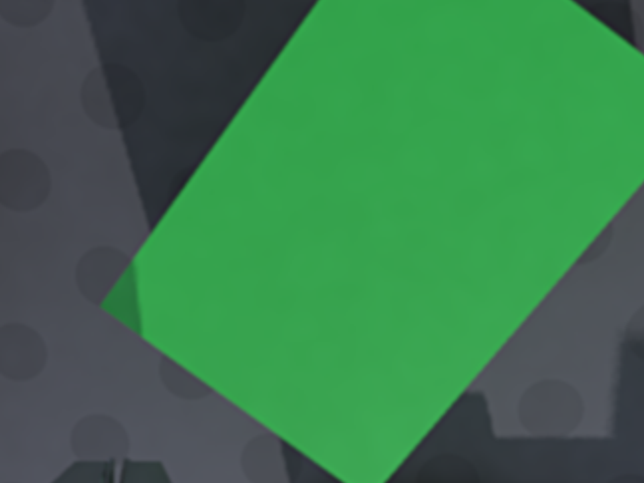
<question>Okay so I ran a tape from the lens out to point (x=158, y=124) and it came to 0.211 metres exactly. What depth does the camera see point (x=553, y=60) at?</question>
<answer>~0.162 metres</answer>
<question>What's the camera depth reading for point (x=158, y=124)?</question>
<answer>0.211 metres</answer>
